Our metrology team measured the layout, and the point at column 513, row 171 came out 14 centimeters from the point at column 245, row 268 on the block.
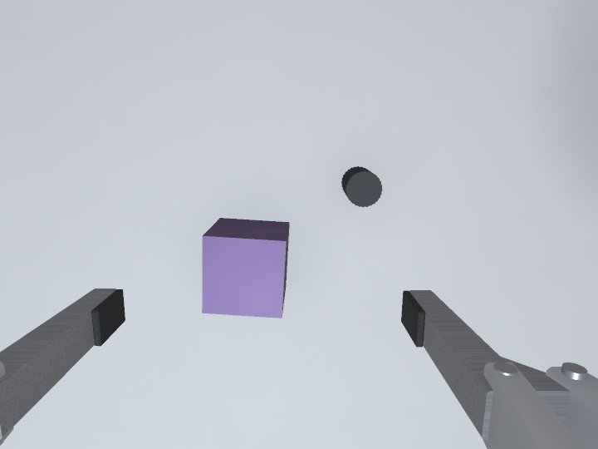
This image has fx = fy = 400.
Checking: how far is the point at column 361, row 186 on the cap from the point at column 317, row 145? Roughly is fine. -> 4 centimeters
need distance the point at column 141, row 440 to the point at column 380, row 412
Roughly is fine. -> It comes to 14 centimeters.
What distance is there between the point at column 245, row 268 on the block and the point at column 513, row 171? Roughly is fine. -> You said it's 14 centimeters.
